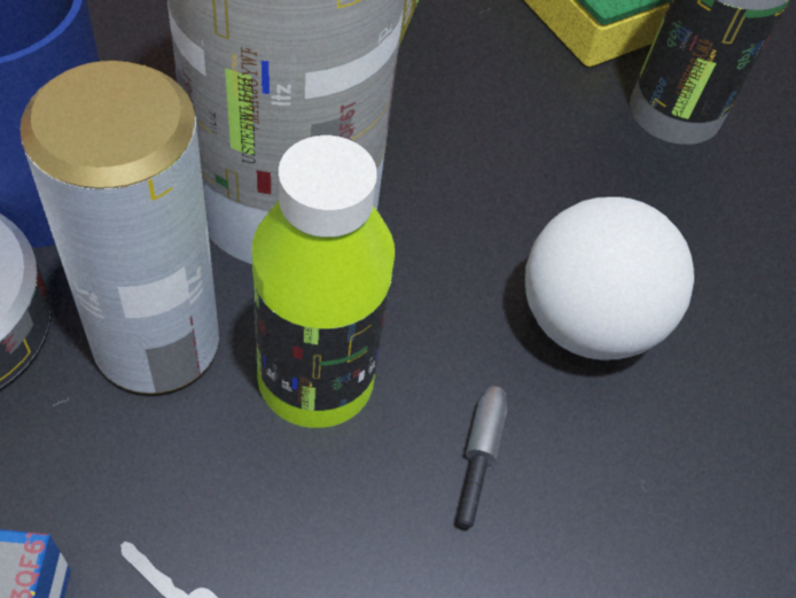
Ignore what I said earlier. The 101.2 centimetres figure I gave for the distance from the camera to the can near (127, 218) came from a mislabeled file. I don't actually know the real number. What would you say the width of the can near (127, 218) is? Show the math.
Distance from the camera ≈ 31.3 cm
Edges: (59, 250), (204, 202)
Span in pixels = sqrt((204 - 59)^2 + (250 - 202)^2) = 153 px
Focal length ≈ 940 px
True span = distance from the camera * span in pixels / focal length = 31.3 * 153 / 940 = 5.1 cm
